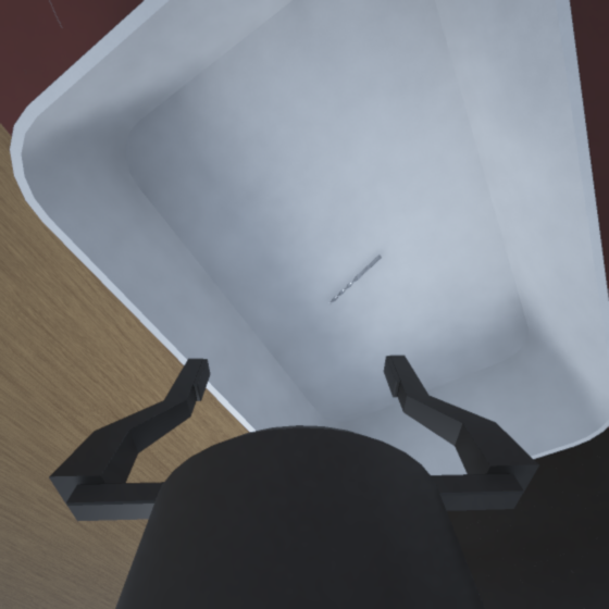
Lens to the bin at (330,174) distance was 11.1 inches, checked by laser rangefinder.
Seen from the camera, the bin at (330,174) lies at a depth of 11.1 inches.
